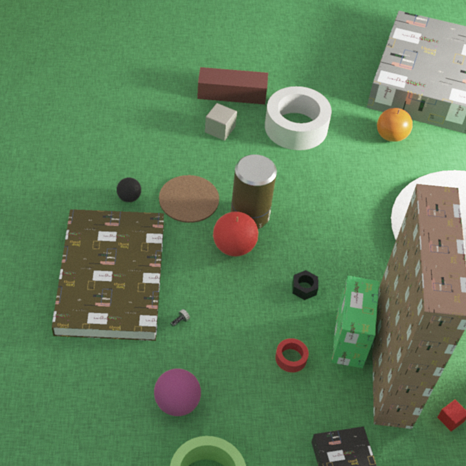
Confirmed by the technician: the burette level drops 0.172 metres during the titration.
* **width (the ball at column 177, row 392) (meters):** 0.065
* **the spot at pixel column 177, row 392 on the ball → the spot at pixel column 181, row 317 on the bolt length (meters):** 0.162
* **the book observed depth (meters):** 1.353
